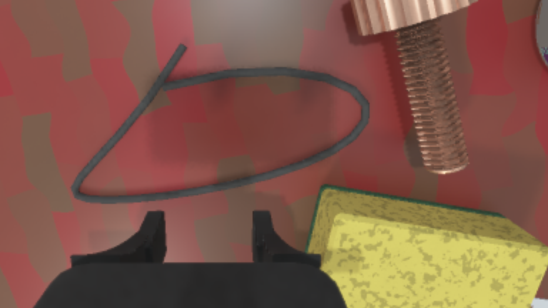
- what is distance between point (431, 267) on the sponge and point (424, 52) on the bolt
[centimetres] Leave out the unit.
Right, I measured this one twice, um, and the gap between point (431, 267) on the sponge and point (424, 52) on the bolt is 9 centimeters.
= 9
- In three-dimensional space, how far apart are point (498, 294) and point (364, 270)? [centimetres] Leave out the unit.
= 5.9
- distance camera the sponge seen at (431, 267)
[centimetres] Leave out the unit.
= 17.1
